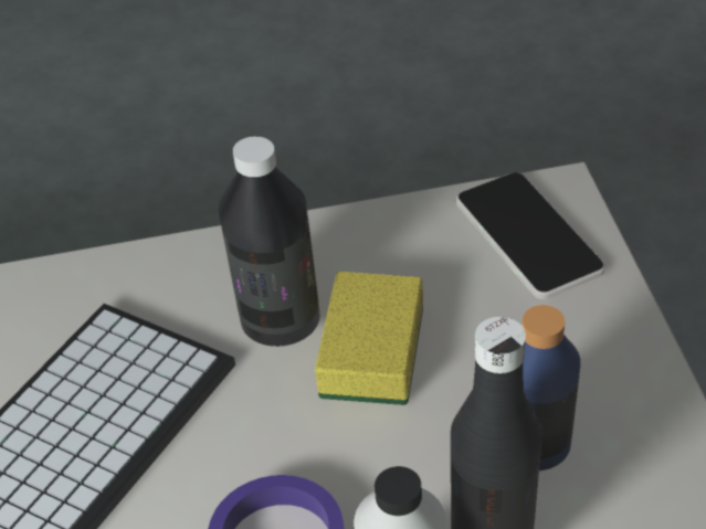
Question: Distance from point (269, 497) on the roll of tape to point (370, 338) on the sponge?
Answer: The distance is about 15.7 cm.

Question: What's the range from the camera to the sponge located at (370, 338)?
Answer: Approximately 100 cm.

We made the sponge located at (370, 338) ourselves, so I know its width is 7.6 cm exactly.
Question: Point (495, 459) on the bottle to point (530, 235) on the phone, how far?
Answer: I get 38.1 cm.

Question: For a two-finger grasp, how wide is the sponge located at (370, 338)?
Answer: No need to estimate: it's 7.6 cm.

